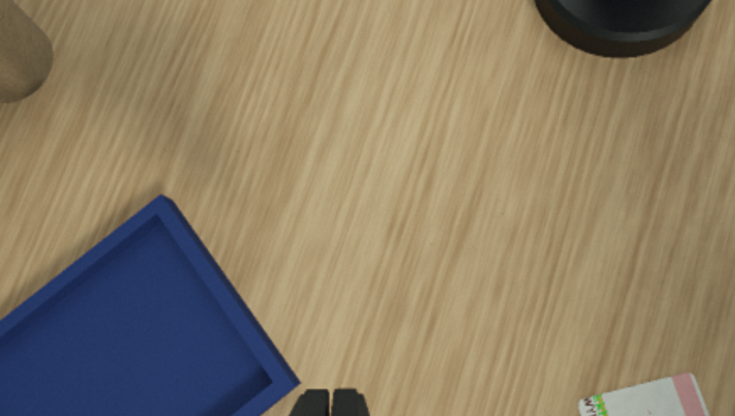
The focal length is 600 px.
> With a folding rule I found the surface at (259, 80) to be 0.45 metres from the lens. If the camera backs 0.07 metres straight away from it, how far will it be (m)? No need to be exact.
0.52 metres
